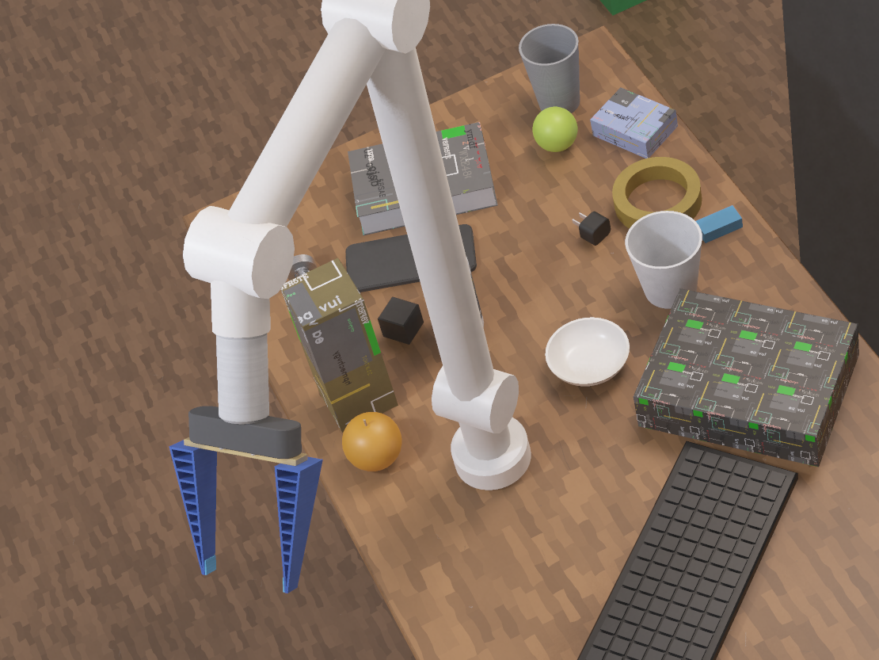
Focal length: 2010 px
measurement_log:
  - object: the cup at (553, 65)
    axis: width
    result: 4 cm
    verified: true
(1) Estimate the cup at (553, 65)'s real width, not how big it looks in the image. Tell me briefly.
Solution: 4 cm
